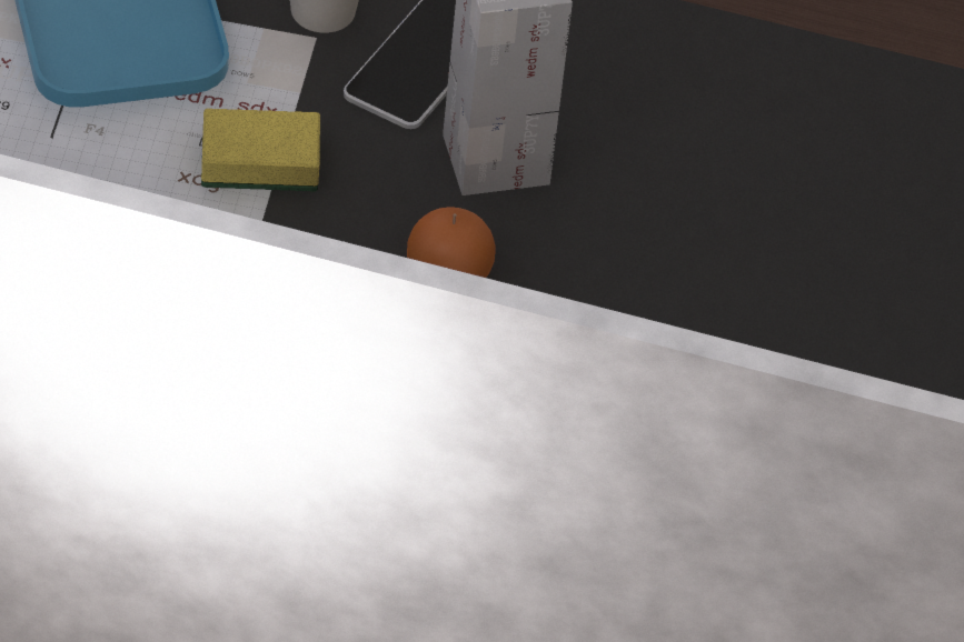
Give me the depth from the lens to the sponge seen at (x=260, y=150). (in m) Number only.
4.01
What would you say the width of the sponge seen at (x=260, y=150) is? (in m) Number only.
0.07
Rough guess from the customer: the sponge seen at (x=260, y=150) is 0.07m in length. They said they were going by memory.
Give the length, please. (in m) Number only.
0.1
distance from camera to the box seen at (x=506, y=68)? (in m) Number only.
3.92
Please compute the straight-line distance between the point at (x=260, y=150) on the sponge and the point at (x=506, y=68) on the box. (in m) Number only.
0.23
